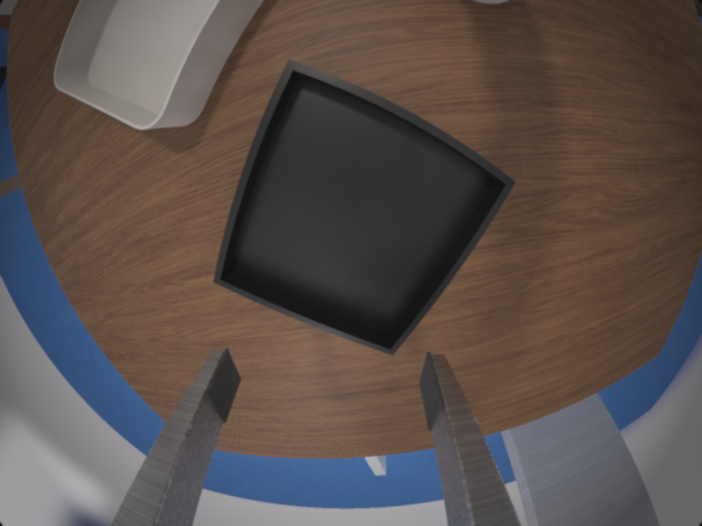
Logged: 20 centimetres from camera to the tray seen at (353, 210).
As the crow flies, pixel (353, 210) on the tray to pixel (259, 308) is 13.2 centimetres.
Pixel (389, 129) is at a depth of 17.1 centimetres.
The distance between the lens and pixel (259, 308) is 25 centimetres.
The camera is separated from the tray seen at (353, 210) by 20 centimetres.
